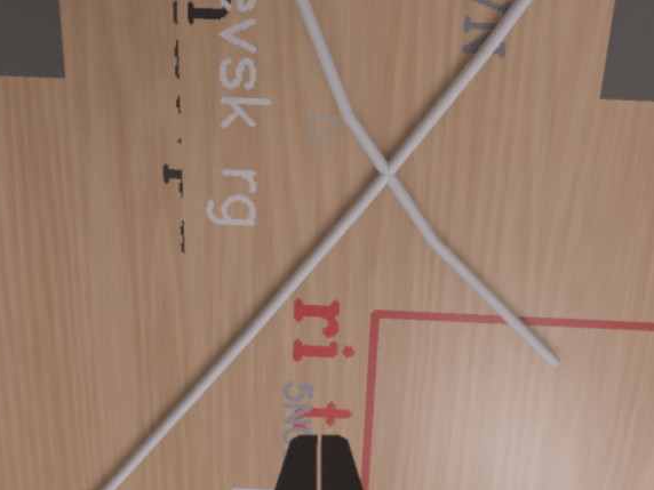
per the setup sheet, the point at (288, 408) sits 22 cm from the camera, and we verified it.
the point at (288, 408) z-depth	22 cm.
